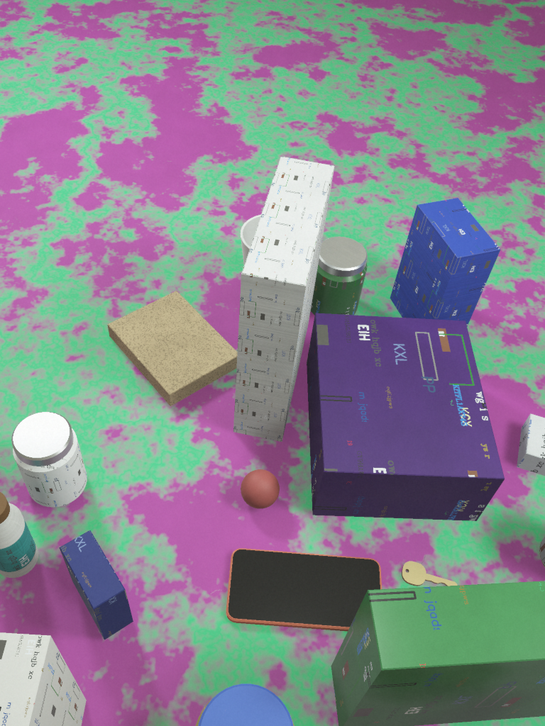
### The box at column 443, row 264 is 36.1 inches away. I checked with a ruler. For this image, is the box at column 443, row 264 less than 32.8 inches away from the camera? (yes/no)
no

